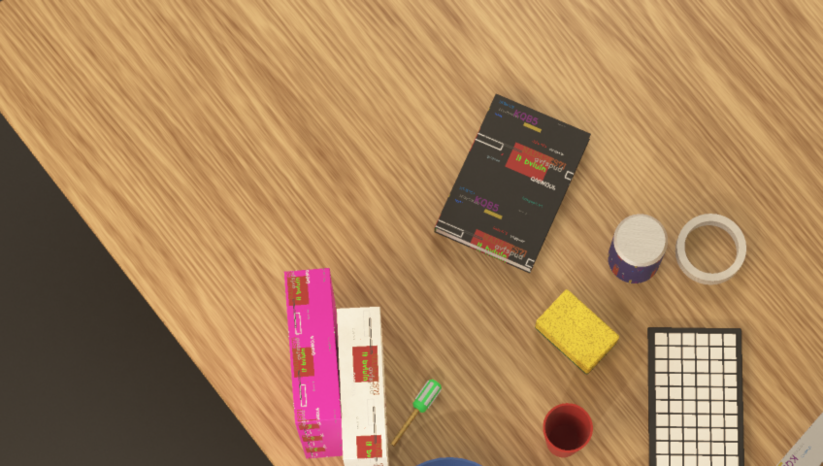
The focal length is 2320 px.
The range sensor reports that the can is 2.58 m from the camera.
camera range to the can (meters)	2.58
